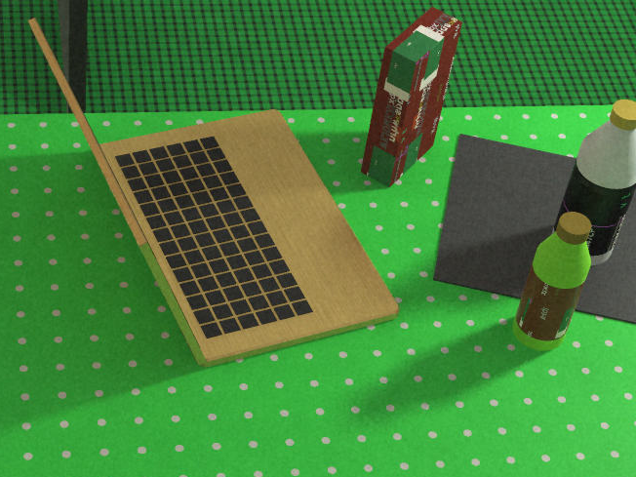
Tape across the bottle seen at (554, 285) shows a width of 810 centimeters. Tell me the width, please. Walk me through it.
810 centimeters can't be right, so I'll go by the picture.
Distance ≈ 150.5 cm
Opposite edges: (530, 272), (582, 289)
Apparent size = √((582 − 530)² + (289 − 272)²) = 55 px
Focal length ≈ 1590 px
Actual size = distance × apparent size ÷ focal length = 150.5 × 55 ÷ 1590 = 5.2 cm
